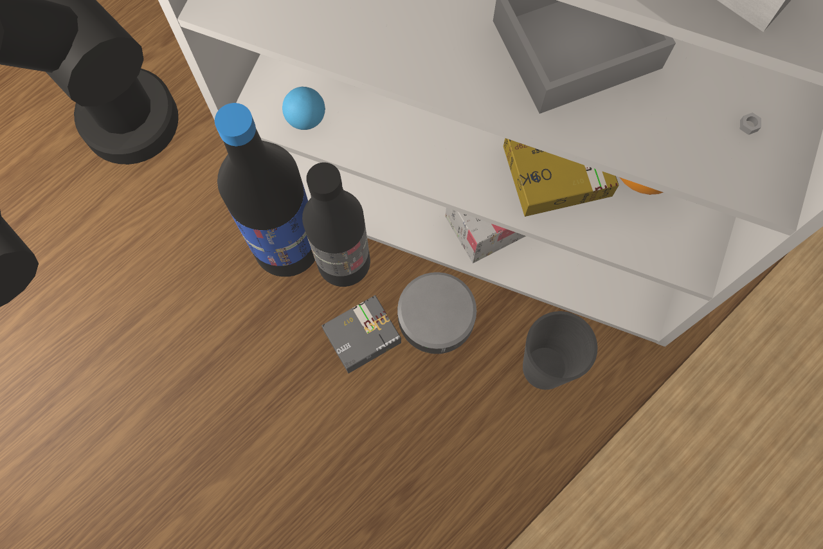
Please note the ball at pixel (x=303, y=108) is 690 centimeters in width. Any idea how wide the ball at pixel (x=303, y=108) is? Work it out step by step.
690 centimeters can't be right, so I'll go by the picture.
Distance: about 77.6 cm
Edge pixels: (288, 93), (318, 123)
Size in the image = sqrt((318 - 288)^2 + (123 - 93)^2) = 42 px
Focal length: about 850 px
Physical size = distance * size in the image / focal length = 77.6 * 42 / 850 = 3.8 cm
